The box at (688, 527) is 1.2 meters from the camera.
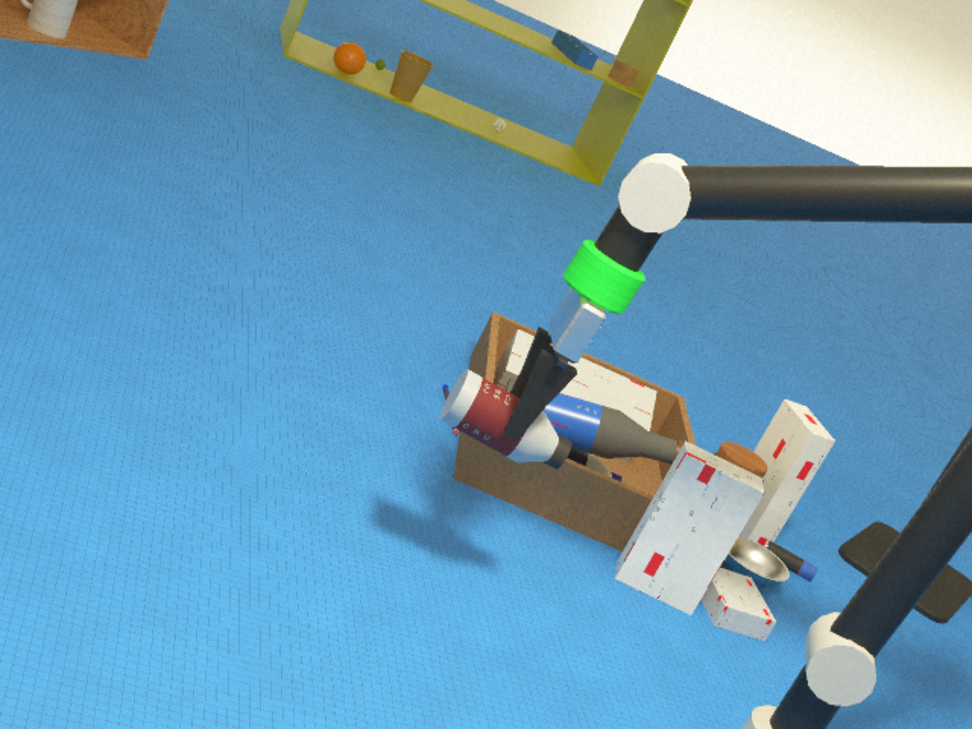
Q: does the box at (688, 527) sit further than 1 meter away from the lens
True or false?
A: True.
